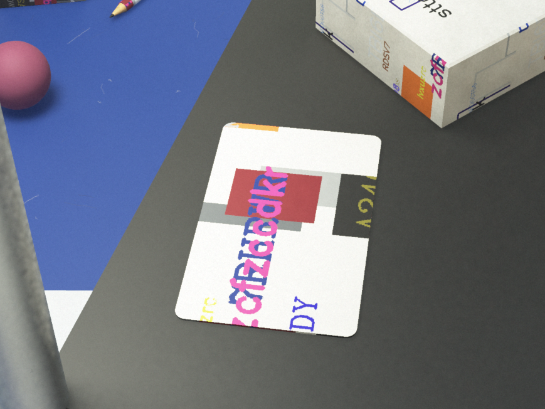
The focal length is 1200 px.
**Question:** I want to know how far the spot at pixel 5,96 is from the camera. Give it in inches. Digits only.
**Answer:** 27

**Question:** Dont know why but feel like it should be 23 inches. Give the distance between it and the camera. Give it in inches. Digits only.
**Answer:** 27

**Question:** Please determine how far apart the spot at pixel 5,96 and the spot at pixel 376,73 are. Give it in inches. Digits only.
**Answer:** 12.6

